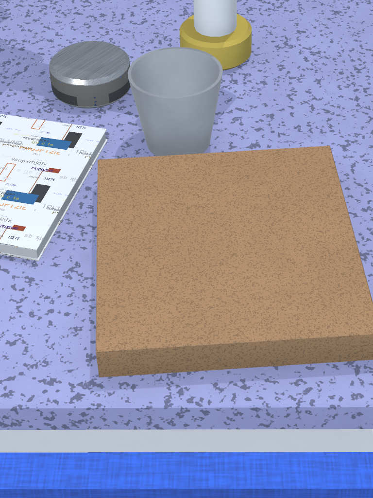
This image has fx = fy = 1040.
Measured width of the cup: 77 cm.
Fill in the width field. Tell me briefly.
I think there's been a mix-up: it looks like 77 mm, not 77 cm.
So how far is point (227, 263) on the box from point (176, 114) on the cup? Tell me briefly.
I'd say 181 mm.
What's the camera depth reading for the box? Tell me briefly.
Around 854 mm.
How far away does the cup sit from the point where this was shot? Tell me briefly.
Close to 964 mm.
